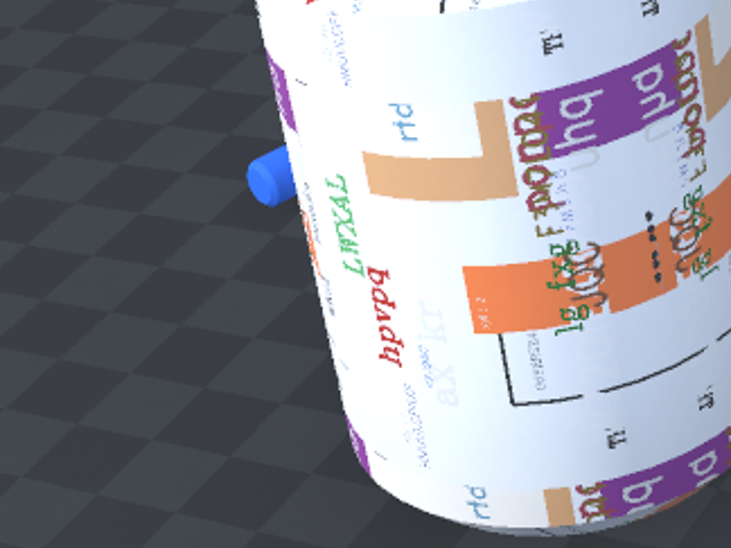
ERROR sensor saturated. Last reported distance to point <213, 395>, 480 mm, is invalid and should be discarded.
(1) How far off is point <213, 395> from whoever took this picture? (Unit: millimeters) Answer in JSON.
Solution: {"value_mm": 413}
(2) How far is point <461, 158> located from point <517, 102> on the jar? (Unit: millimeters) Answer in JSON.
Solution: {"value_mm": 10}
